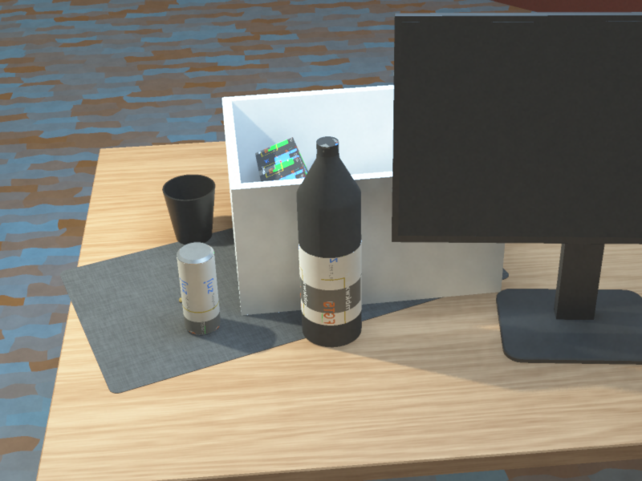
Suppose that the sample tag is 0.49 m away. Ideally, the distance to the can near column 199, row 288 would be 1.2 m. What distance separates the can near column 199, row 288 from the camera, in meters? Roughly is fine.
1.5 m or so.
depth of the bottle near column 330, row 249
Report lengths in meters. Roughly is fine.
1.4 m from the camera.
